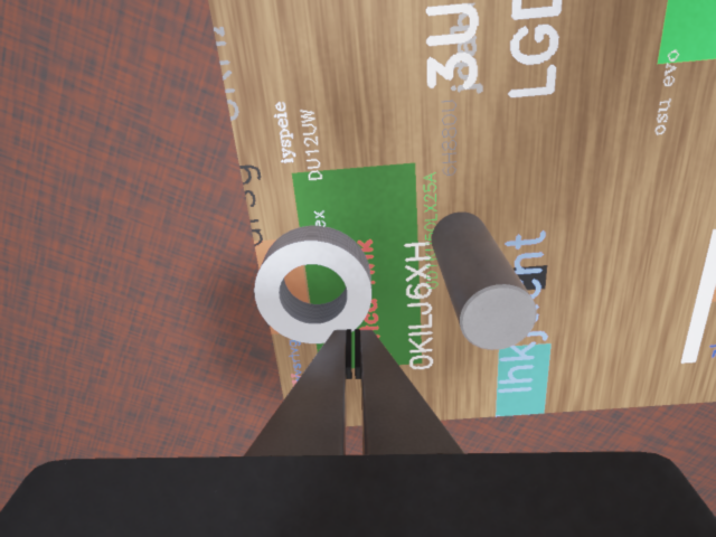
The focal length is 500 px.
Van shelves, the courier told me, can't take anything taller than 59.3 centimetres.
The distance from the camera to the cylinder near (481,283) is 17.2 centimetres.
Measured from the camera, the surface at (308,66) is 20.7 centimetres away.
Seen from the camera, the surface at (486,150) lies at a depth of 22.3 centimetres.
